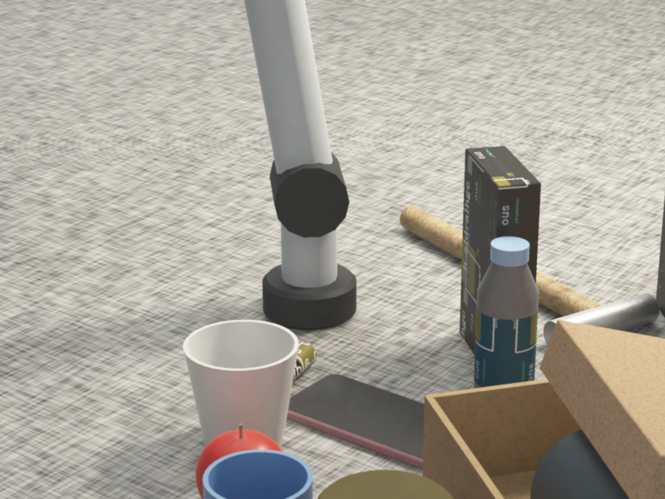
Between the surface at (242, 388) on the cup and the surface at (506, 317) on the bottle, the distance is 22 centimetres.
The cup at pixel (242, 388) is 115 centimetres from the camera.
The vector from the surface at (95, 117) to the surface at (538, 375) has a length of 84 centimetres.
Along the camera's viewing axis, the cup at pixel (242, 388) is 115 centimetres out.
